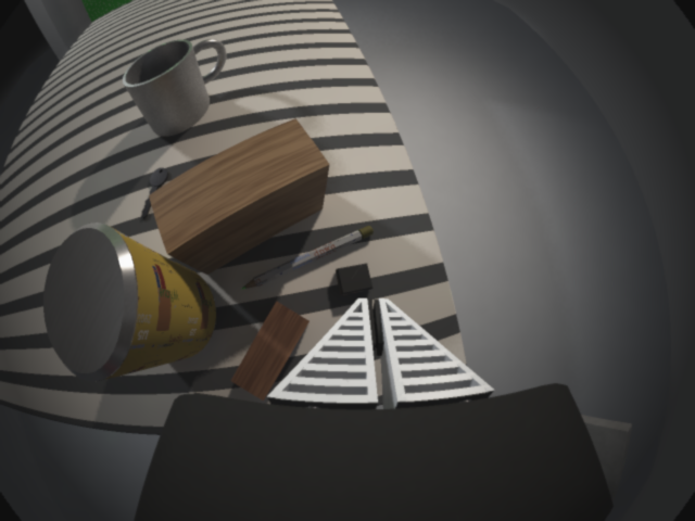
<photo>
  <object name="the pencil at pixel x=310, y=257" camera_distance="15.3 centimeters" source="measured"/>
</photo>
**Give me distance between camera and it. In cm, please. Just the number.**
15.3

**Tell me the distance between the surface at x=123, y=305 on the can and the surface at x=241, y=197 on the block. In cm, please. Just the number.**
6.8

